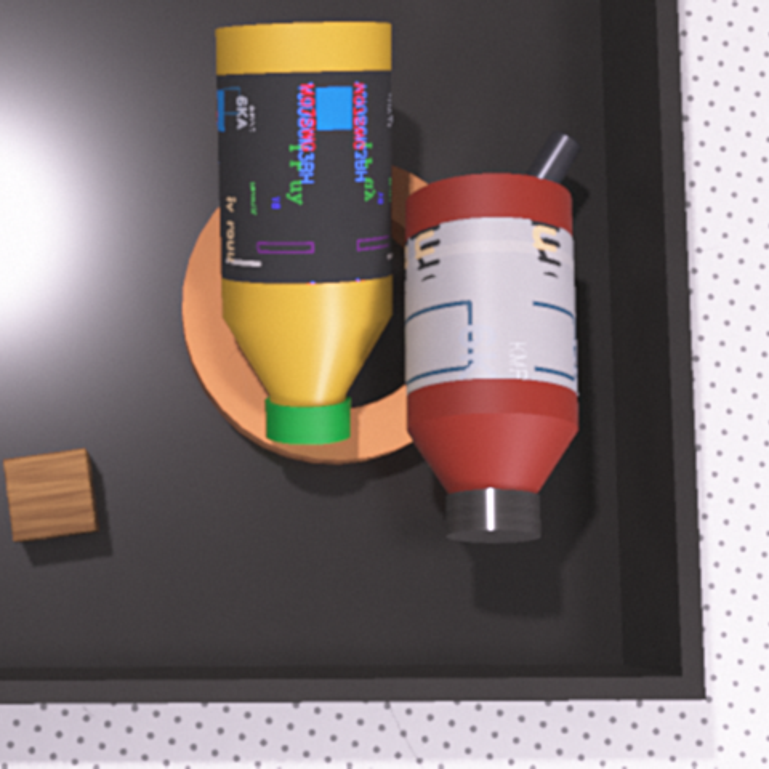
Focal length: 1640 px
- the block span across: 1.2 inches.
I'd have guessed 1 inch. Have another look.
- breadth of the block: 1.2 inches.
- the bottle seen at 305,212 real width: 2.2 inches.
